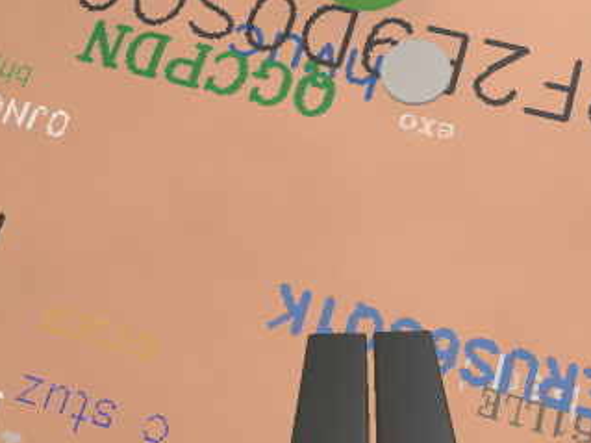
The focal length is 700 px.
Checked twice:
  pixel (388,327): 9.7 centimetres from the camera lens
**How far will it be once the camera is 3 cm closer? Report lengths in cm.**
That would be 6.7 cm.

